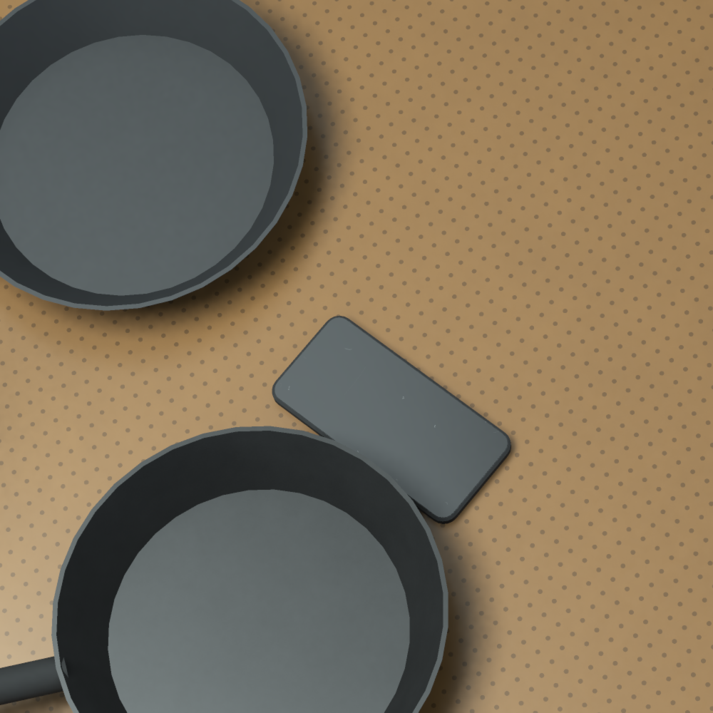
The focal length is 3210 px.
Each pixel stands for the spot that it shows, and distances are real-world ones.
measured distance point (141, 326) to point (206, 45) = 0.2 m.
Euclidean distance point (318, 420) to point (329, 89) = 0.23 m.
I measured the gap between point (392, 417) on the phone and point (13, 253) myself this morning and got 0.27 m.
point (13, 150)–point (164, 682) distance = 0.38 m.
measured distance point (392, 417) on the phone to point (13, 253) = 0.27 m.
